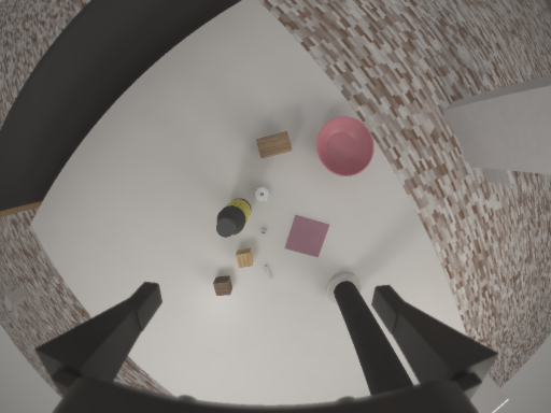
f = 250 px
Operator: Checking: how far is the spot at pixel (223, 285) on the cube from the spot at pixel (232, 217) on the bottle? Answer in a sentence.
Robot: The distance from the spot at pixel (223, 285) on the cube to the spot at pixel (232, 217) on the bottle is 21.8 centimetres.
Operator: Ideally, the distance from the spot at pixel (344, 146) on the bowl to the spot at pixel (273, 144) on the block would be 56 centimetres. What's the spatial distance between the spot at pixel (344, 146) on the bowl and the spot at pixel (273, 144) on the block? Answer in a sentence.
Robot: A string stretched from the spot at pixel (344, 146) on the bowl to the spot at pixel (273, 144) on the block would measure 16.4 centimetres.
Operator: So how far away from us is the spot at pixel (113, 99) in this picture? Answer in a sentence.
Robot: Seen from the camera, the spot at pixel (113, 99) lies at a depth of 59.7 centimetres.
